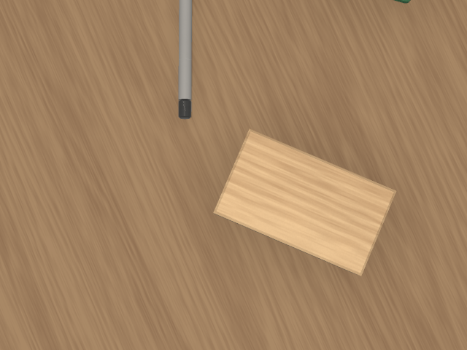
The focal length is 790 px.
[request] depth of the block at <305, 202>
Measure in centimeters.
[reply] 45 centimetres
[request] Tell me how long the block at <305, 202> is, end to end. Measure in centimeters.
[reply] 9 centimetres
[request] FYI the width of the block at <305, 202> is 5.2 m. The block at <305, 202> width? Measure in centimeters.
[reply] It looks closer to 5.2 centimetres, so I'd double-check that 5.2 m.
